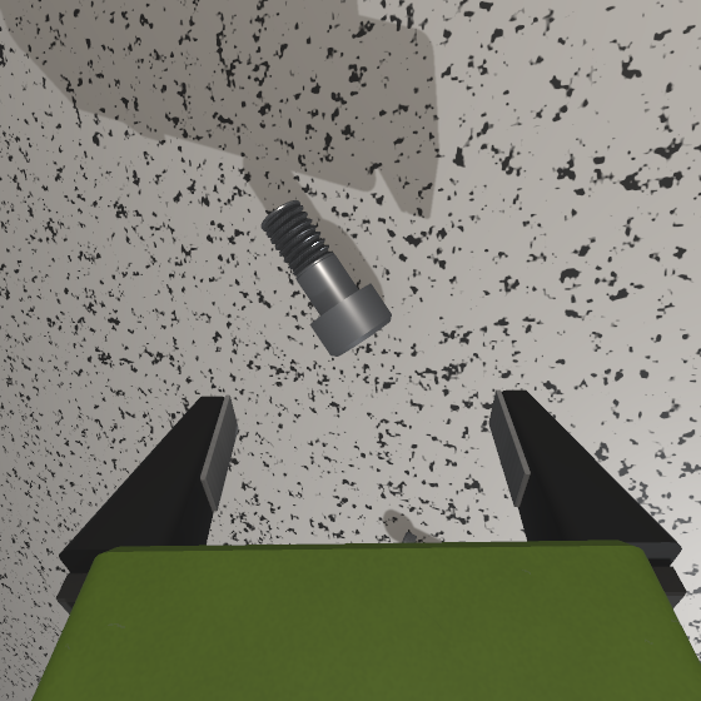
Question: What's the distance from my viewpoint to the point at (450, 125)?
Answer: ~178mm

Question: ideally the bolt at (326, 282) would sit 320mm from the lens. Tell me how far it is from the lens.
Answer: ~187mm

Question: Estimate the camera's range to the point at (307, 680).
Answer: ~63mm

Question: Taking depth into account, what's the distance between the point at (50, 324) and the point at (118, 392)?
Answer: ~59mm

